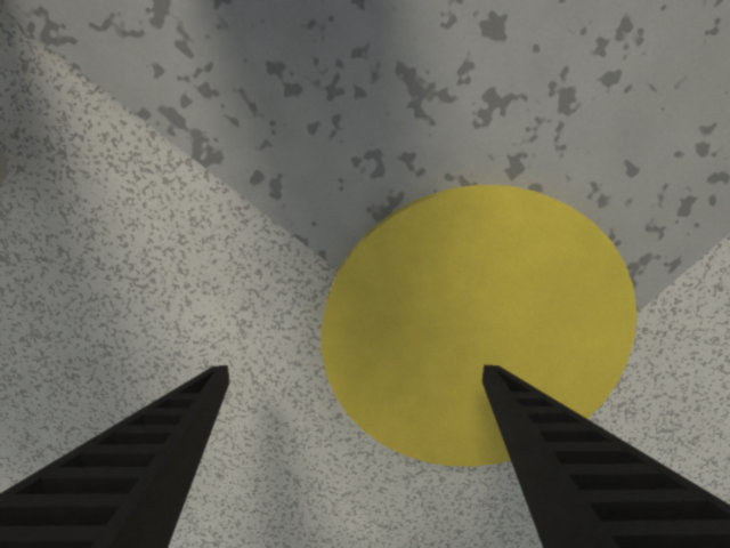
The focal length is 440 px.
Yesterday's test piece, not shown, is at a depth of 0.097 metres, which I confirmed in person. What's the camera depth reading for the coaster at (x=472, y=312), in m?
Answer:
approx. 0.122 metres
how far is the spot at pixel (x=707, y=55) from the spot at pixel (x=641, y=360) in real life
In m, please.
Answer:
approx. 0.082 metres
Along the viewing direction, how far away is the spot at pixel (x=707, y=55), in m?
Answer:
approx. 0.103 metres
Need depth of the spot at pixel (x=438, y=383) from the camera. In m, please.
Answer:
approx. 0.13 metres
